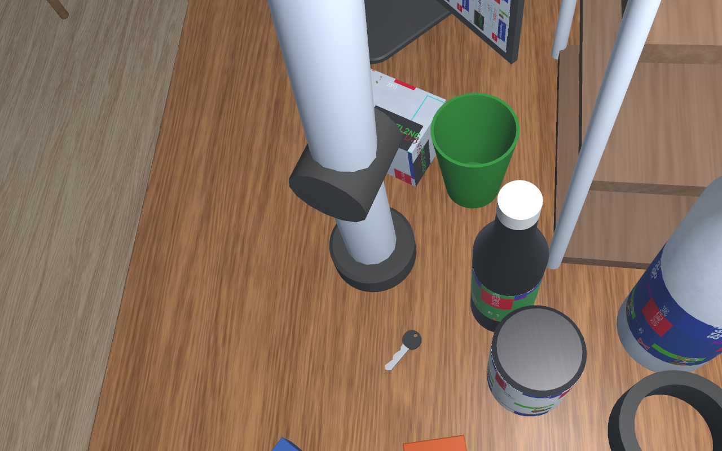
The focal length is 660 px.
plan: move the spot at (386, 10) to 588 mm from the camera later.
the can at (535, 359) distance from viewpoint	520 mm
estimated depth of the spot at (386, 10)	817 mm
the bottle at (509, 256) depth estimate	494 mm
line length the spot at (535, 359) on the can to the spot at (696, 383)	152 mm
